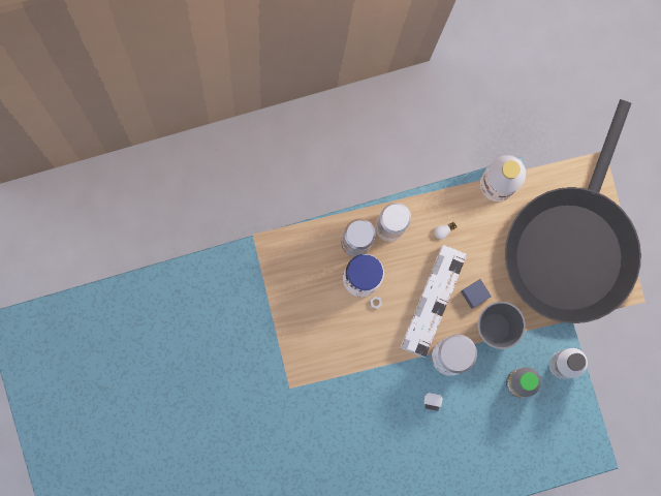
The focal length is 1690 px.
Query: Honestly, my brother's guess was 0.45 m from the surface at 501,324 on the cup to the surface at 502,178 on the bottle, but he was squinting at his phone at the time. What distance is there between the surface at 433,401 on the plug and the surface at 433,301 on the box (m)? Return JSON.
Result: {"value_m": 0.18}
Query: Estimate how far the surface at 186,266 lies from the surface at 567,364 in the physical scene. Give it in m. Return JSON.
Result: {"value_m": 0.68}
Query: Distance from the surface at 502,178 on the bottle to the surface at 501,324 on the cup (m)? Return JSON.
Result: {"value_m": 0.28}
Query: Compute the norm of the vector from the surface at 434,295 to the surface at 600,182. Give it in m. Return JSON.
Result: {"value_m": 0.35}
